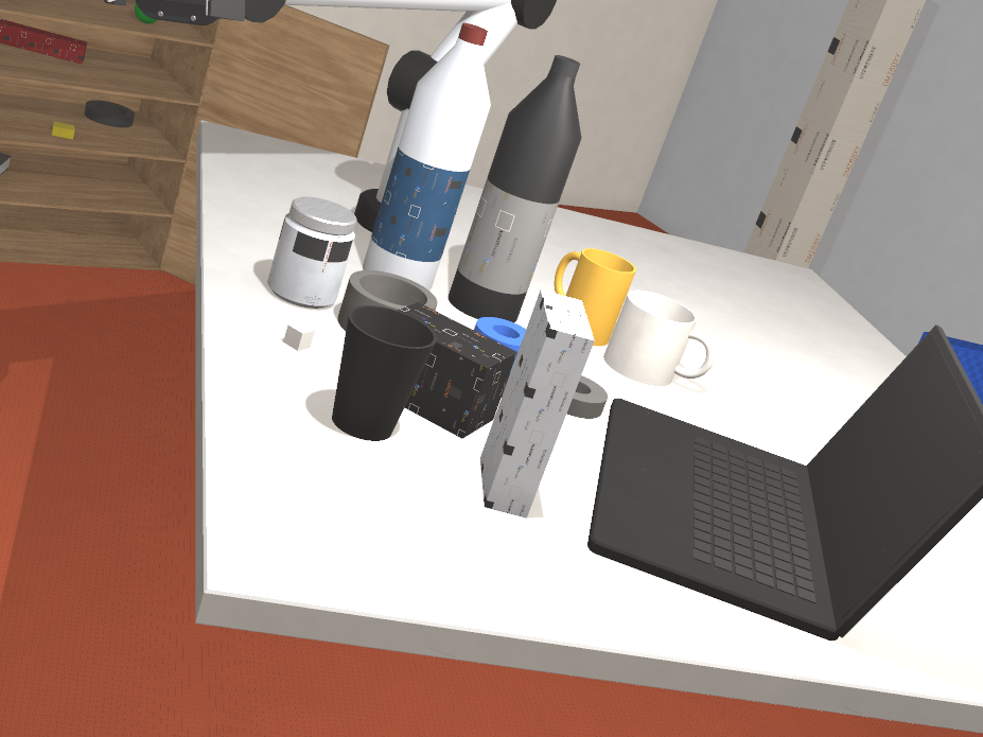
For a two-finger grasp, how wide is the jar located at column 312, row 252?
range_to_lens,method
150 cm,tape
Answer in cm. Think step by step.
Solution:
Depth = 150.0 cm (as stated)
Edge pixels: (278, 243), (346, 262)
Apparent size = sqrt((346 - 278)**2 + (262 - 243)**2) = 71 px
Focal length ~ 1310 px
Physical size = depth * apparent size / focal length = 150.0 * 71 / 1310 = 8.1 cm
